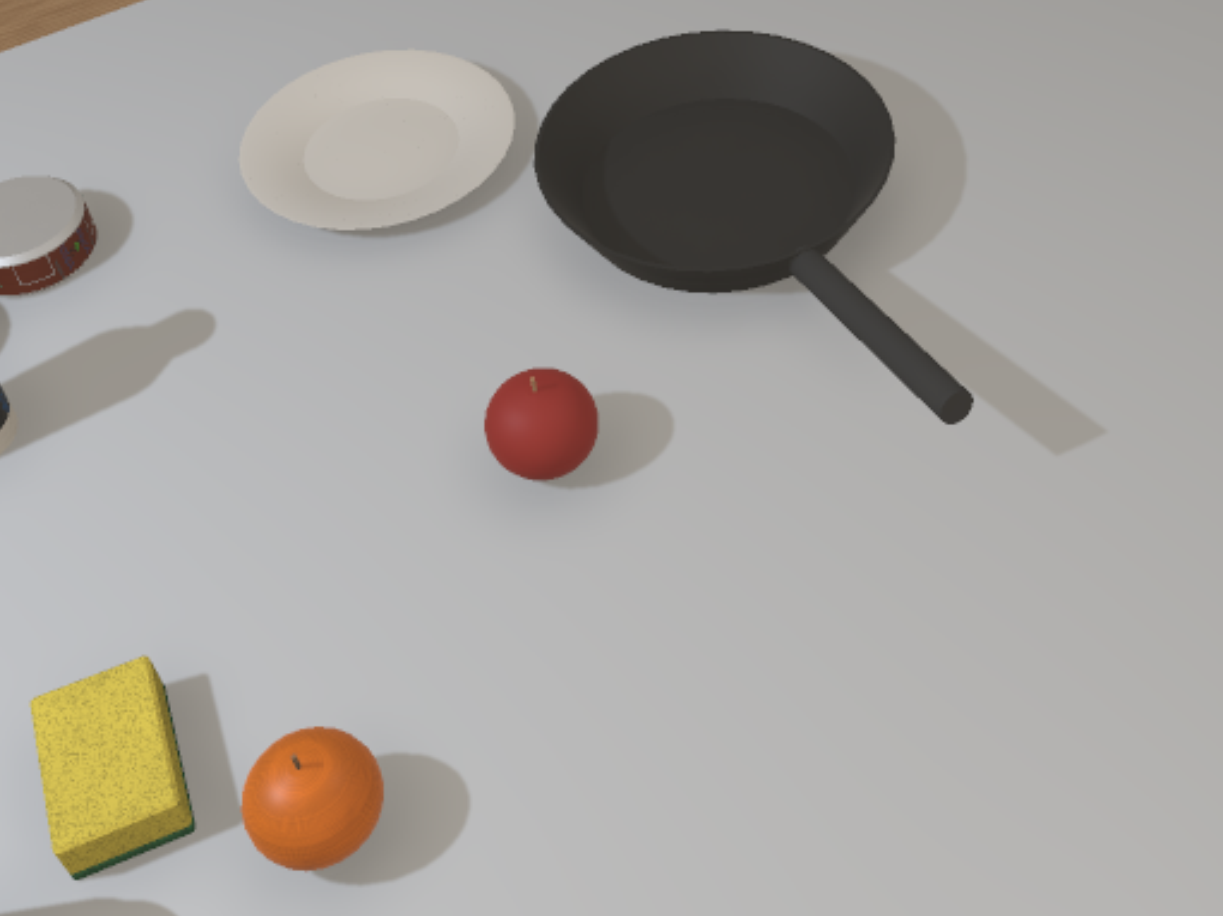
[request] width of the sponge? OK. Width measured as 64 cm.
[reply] It looks closer to 64 mm, so I'd double-check that 64 cm.
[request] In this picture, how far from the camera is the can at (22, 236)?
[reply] 1067 mm
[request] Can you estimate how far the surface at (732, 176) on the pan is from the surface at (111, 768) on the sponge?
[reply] 530 mm
